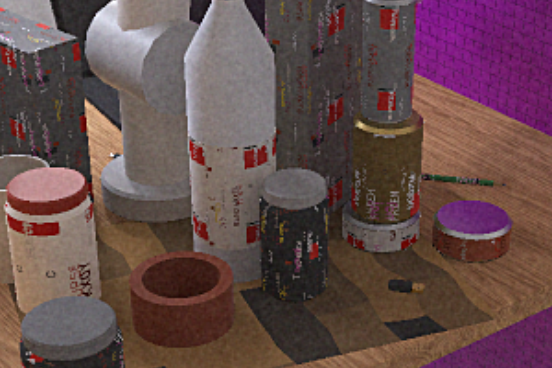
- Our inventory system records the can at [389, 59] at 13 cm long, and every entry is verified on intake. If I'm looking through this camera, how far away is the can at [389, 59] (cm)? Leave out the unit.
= 123
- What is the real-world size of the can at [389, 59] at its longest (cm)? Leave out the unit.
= 13
